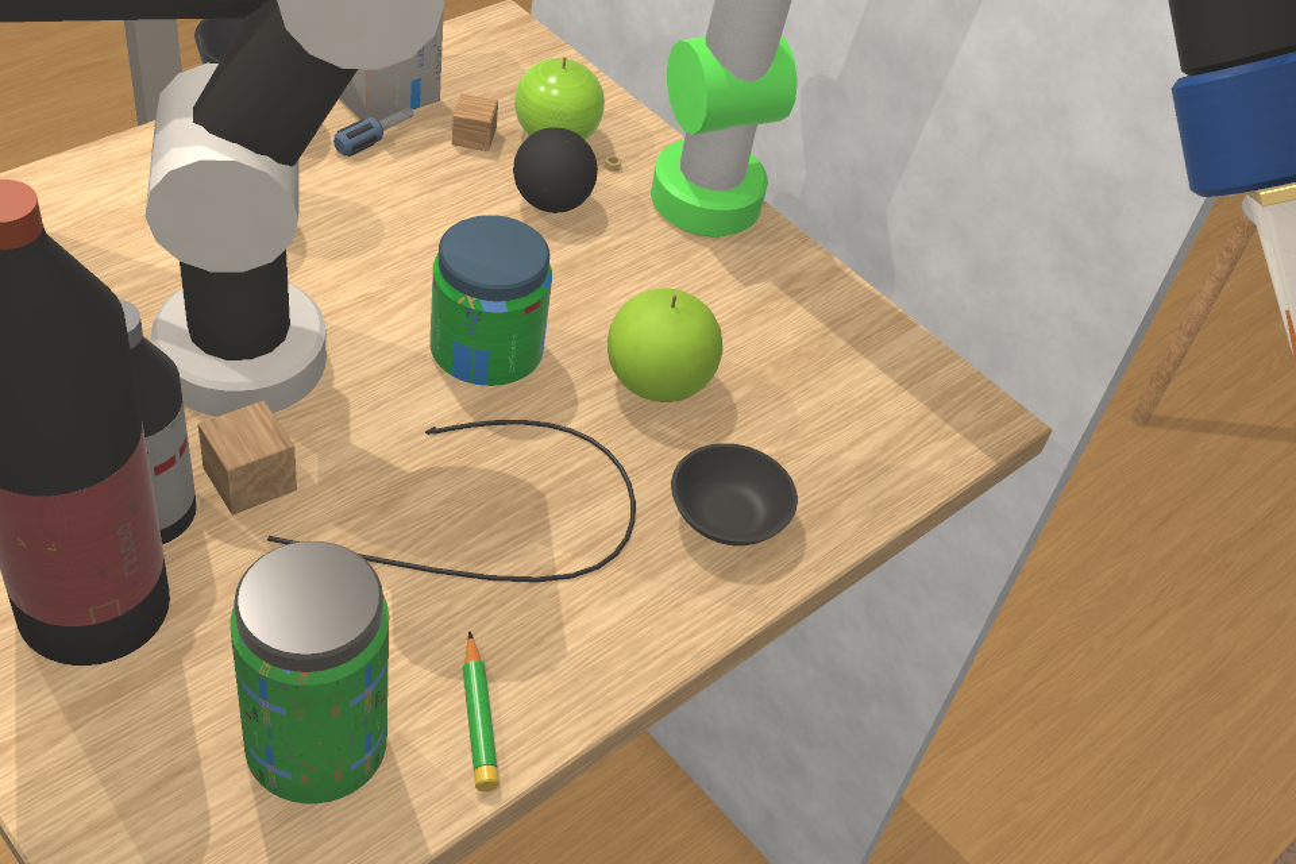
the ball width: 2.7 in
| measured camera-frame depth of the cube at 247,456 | 39.7 in. |
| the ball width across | 2.7 in. |
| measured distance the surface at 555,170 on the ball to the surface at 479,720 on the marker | 19.6 in. |
